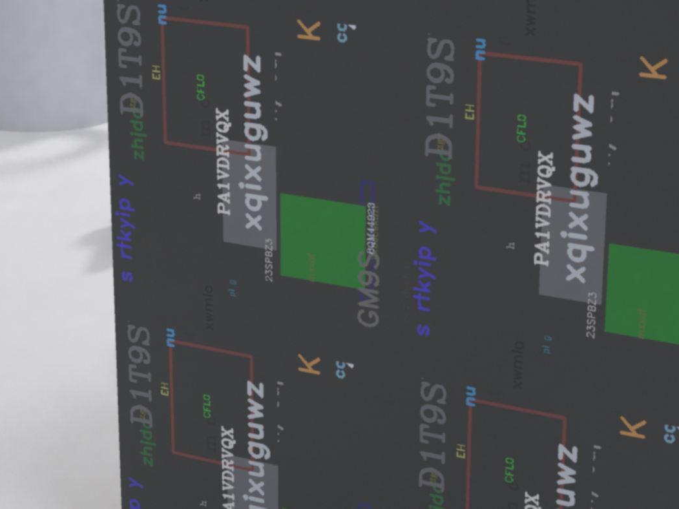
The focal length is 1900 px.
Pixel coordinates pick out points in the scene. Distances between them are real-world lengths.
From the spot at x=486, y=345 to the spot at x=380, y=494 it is 0.05 m.
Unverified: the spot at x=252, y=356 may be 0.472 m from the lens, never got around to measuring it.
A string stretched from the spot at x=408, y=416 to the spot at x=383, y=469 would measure 0.016 m.
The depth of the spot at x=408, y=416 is 0.441 m.
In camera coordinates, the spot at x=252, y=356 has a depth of 0.456 m.
